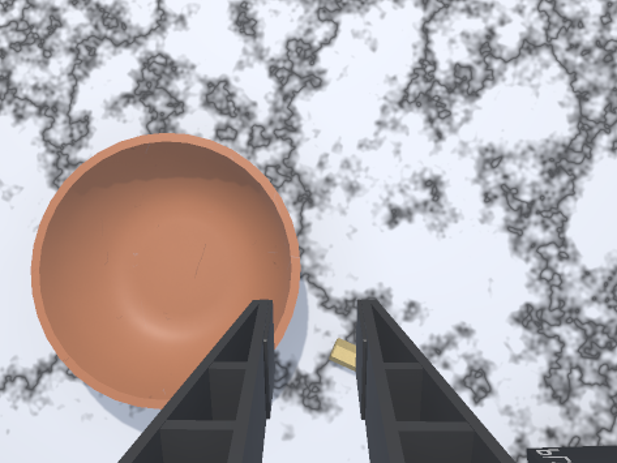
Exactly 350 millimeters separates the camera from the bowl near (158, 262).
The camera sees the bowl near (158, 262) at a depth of 350 millimeters.
